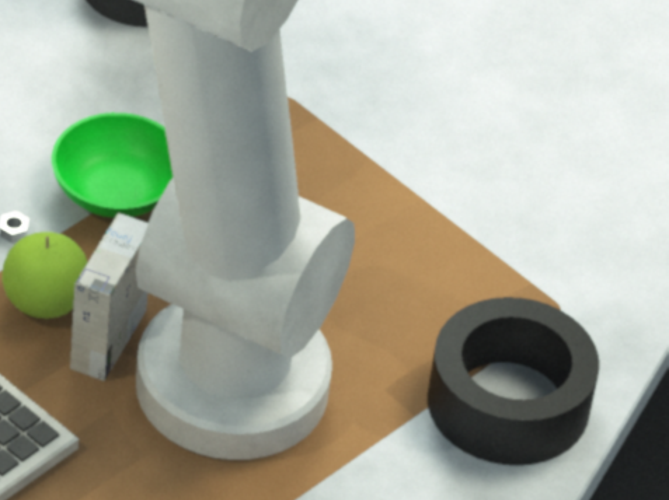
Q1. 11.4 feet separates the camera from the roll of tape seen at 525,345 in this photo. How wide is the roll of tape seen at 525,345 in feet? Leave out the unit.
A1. 0.5

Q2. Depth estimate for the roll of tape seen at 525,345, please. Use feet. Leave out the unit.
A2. 11.4

